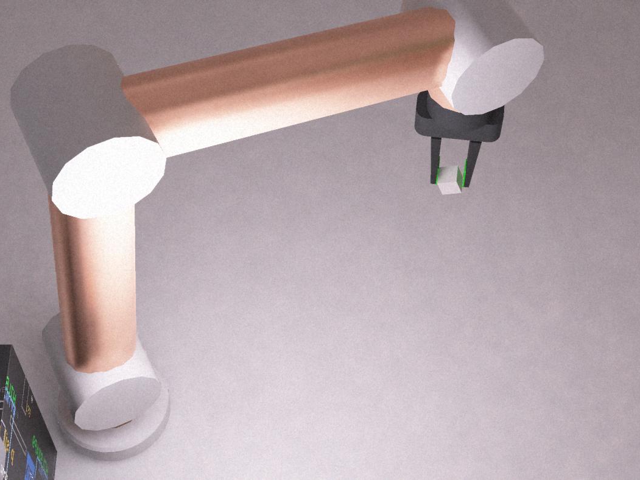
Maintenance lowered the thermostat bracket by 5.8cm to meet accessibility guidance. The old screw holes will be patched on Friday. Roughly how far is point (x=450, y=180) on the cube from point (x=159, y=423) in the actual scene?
45.5cm.
